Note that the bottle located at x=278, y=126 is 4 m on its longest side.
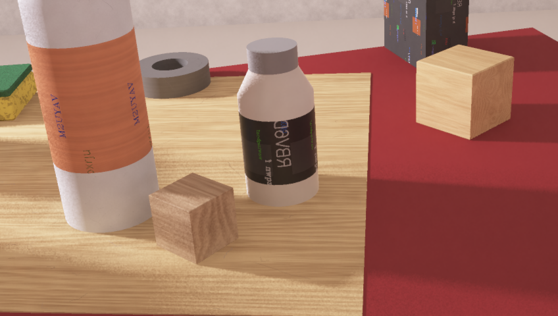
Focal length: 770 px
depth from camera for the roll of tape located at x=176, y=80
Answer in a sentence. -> I'd say 25.7in.
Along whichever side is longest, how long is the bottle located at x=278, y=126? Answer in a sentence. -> 4 m can't be right. It looks like about 4in.
